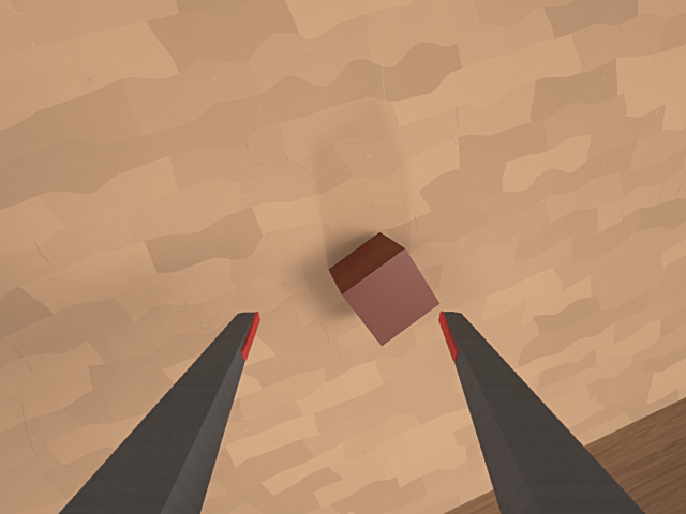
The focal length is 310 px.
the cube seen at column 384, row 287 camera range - 173 millimetres
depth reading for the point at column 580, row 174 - 231 millimetres
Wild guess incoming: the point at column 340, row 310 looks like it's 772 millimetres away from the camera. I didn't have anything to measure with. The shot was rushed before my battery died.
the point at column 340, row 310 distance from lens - 220 millimetres
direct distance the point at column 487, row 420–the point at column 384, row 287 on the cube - 95 millimetres
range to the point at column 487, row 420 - 83 millimetres
